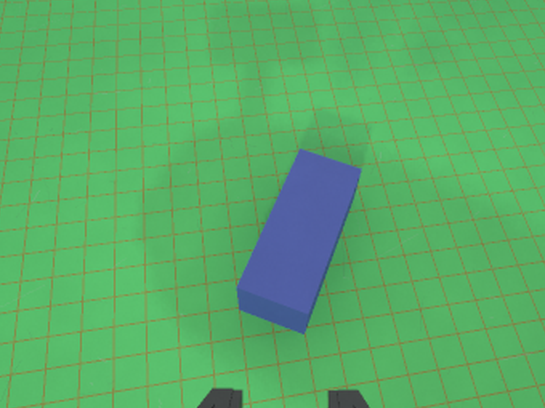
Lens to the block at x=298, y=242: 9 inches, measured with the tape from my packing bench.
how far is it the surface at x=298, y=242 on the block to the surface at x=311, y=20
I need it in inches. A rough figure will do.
7 inches
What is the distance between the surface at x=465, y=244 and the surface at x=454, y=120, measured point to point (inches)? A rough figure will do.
3 inches
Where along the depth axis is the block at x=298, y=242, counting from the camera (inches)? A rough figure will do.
9 inches, as you mentioned.
